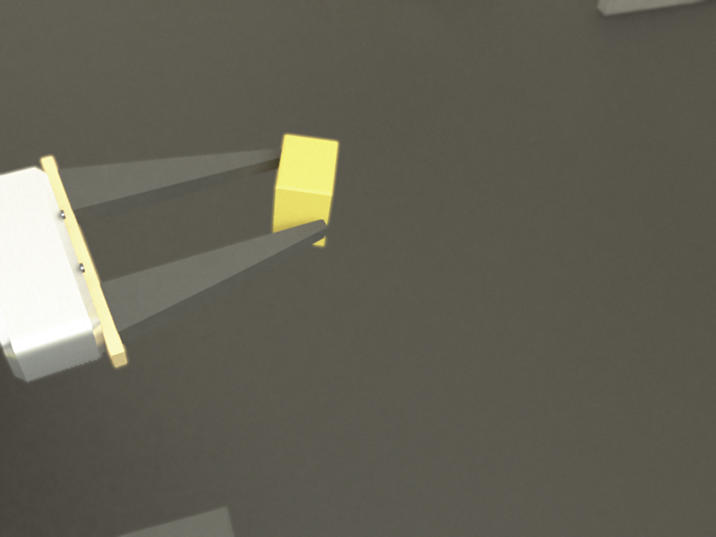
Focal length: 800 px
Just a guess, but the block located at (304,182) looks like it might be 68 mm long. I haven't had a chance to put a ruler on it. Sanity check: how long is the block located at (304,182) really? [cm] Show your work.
Depth ≈ 42.4 cm
Opposite edges: (299, 224), (309, 138)
Size in pixels = √((309 − 299)² + (224 − 138)²) = 87 px
True size = depth × size in pixels ÷ focal length = 42.4 × 87 ÷ 800 = 4.6 cm
